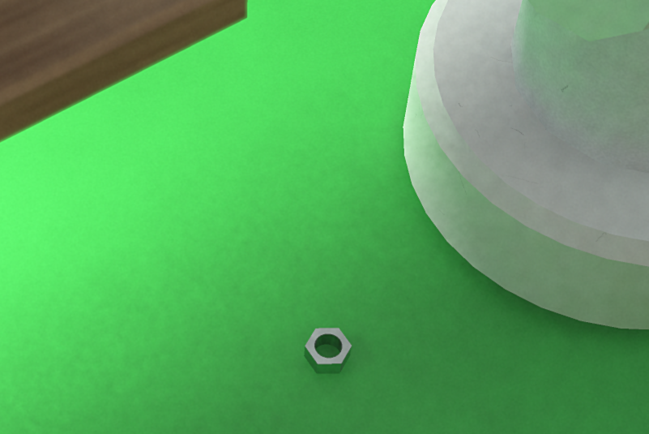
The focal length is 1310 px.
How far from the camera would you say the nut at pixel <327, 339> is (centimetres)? 31.6
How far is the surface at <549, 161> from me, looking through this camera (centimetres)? 31
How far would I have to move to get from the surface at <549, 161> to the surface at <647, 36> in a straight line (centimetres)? 4.4
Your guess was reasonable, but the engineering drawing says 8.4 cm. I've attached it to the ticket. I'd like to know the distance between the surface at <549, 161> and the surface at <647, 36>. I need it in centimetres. 8.4
